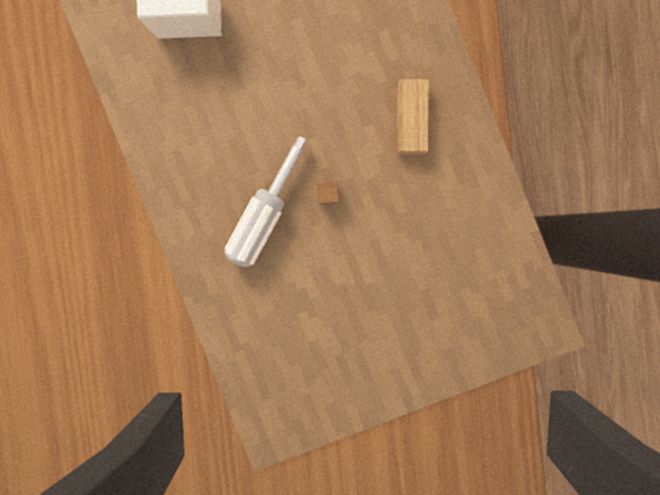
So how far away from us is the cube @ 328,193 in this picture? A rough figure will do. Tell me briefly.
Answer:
The cube @ 328,193 has a depth from the camera of 15 inches.
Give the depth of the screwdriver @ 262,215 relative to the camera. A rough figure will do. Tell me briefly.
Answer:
In camera coordinates, the screwdriver @ 262,215 has a depth of 15 inches.
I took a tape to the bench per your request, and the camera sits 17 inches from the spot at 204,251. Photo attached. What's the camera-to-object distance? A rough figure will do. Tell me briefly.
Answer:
Measured from the camera, the spot at 204,251 is 17 inches away.
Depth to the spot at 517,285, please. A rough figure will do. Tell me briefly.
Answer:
Measured from the camera, the spot at 517,285 is 17 inches away.
